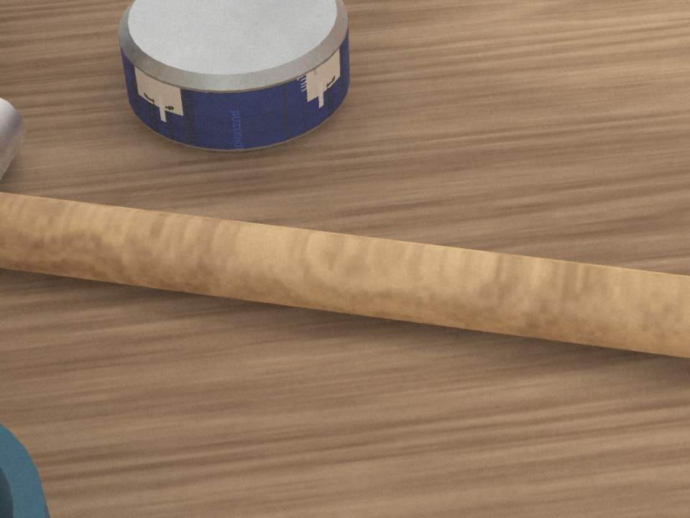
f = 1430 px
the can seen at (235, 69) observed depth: 502 millimeters.
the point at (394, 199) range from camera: 502 millimeters.
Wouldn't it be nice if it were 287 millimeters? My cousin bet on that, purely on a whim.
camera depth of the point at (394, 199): 502 millimeters.
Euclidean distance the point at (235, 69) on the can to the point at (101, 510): 170 millimeters.
